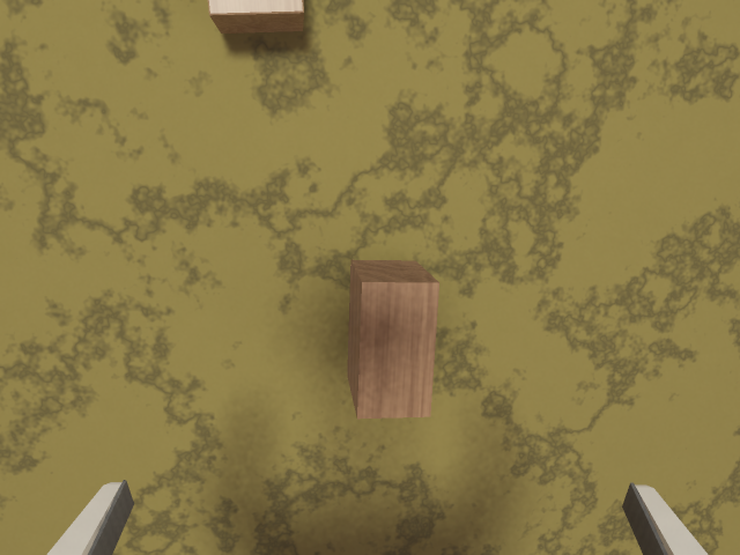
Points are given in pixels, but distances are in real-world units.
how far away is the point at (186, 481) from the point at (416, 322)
0.16 m.
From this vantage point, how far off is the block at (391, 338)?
0.25 m.
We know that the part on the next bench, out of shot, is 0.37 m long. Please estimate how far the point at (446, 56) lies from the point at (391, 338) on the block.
0.14 m.
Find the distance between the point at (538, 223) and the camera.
0.3 m.
